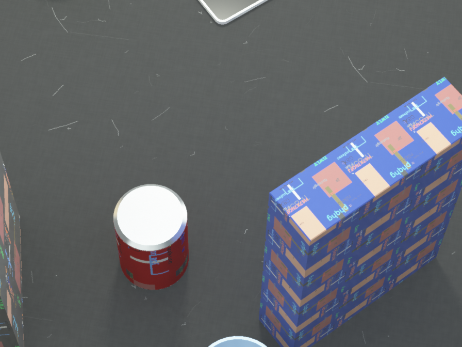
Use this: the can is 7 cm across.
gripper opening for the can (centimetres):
7
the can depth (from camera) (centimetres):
127
